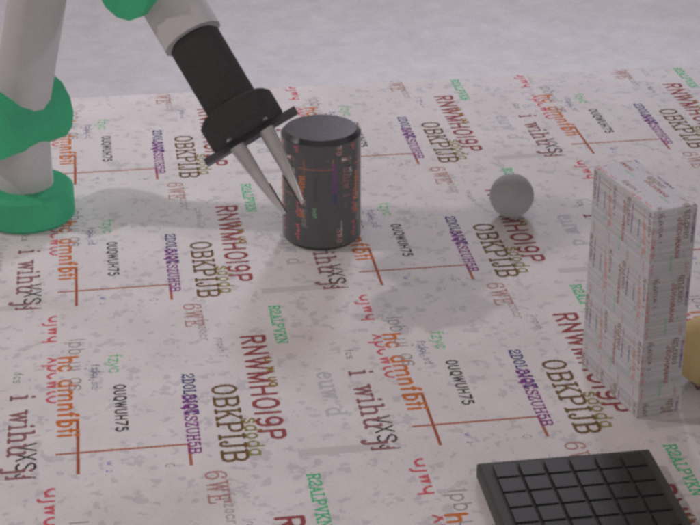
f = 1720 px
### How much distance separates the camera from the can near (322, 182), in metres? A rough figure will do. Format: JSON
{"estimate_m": 1.6}

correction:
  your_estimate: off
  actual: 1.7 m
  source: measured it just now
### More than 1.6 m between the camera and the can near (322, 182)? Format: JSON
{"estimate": true}

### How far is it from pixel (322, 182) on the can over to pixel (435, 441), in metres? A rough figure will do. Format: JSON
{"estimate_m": 0.4}

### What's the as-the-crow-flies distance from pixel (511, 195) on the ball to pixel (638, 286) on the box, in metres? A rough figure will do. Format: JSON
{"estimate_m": 0.4}

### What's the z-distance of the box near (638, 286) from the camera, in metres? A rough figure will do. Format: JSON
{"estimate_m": 1.4}

